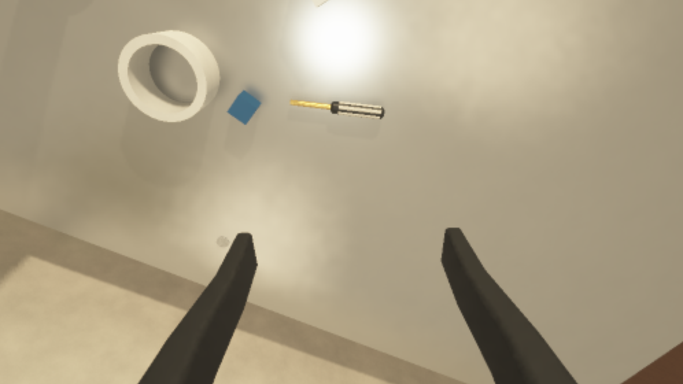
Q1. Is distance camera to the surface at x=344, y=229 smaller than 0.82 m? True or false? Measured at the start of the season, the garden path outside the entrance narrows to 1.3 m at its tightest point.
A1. True.

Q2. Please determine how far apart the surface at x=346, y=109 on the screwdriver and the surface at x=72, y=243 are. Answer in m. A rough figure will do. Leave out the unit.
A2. 0.62

